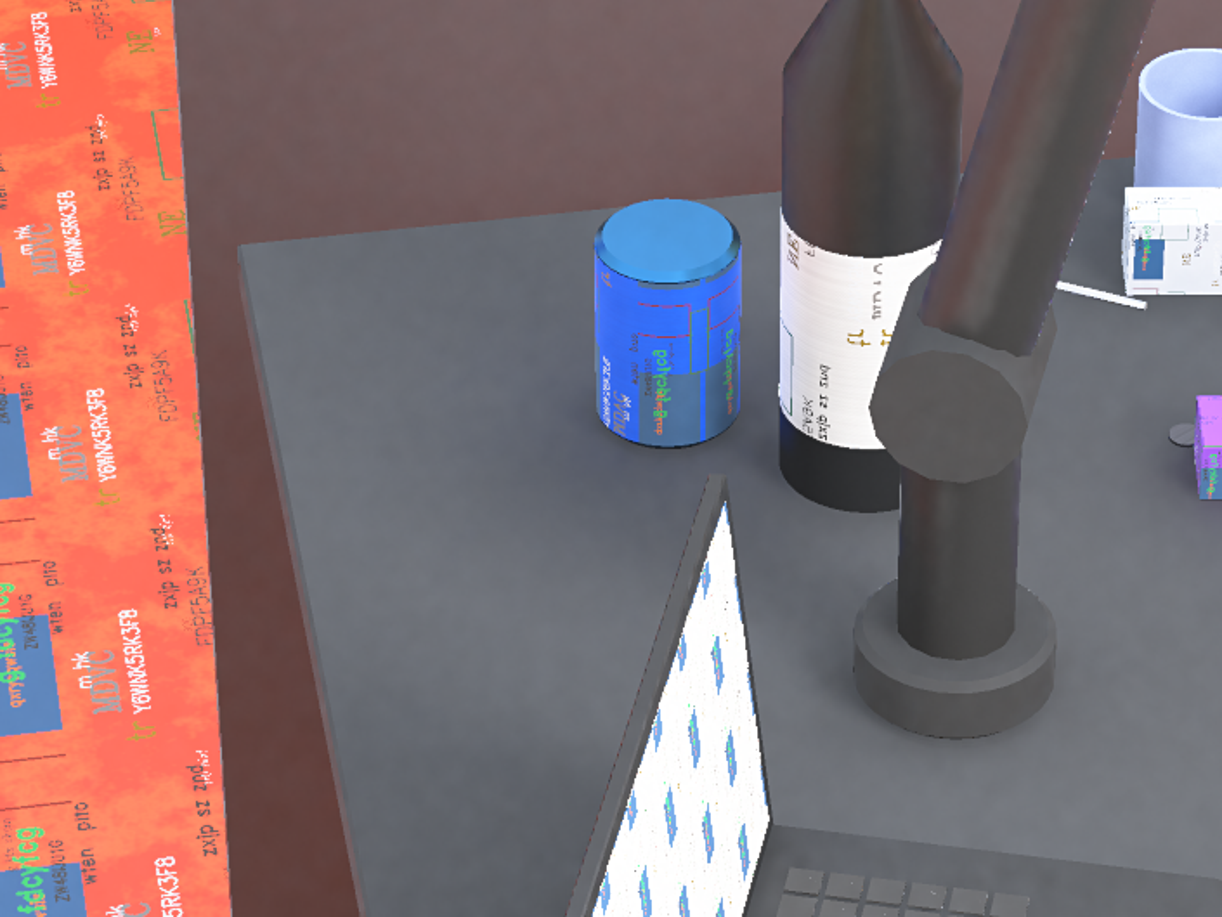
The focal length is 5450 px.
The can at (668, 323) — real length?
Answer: 0.13 meters
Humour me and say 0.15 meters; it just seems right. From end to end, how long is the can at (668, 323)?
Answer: 0.13 meters
